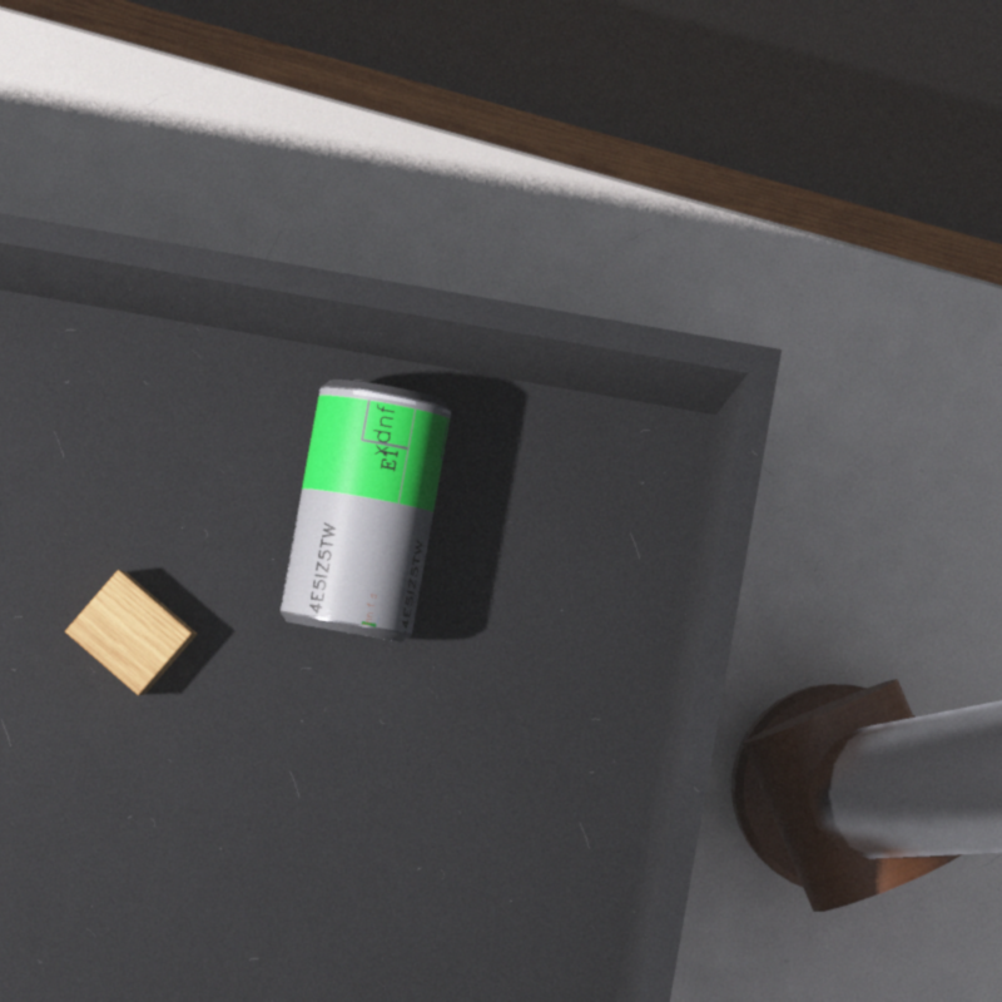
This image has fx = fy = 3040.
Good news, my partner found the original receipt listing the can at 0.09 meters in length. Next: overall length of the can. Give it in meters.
0.09 m.
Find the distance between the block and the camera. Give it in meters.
1.12 m.
